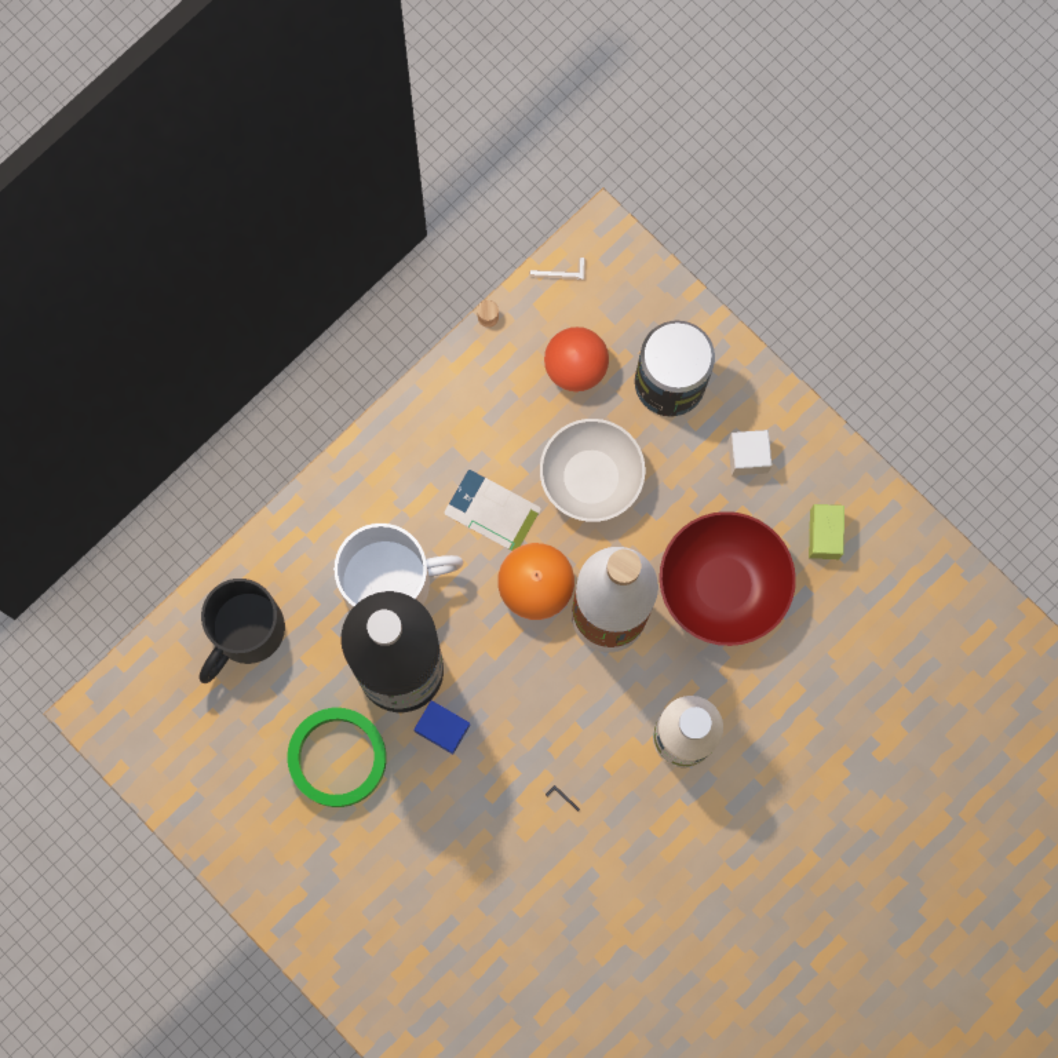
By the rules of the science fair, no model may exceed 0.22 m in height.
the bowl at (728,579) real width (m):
0.14
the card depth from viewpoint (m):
2.27
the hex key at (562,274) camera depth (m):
2.3
